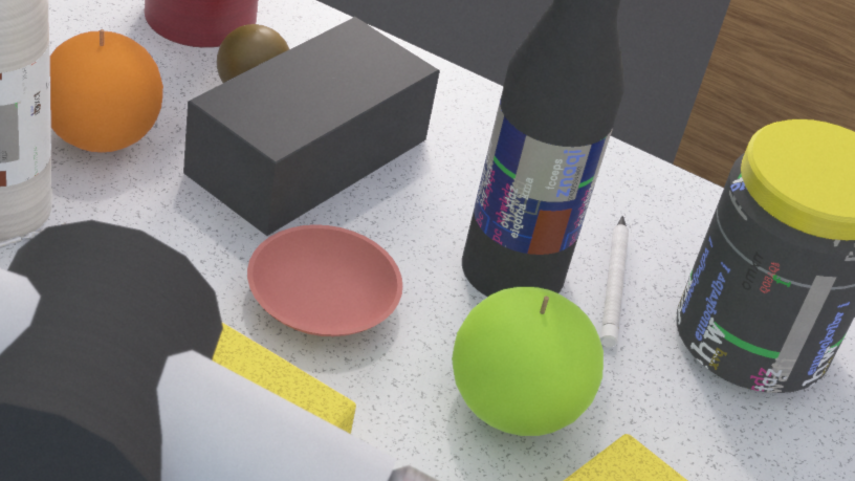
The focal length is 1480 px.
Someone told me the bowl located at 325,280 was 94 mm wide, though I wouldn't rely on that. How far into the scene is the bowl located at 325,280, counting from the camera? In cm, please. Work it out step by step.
Actual size ≈ 8.4 cm
Opposite edges: (247, 280), (401, 280)
Size in the image = 401 - 247 = 154 px
Distance from the camera = focal length · actual size / size in the image = 1480 · 8.4 / 154 = 80.7 cm
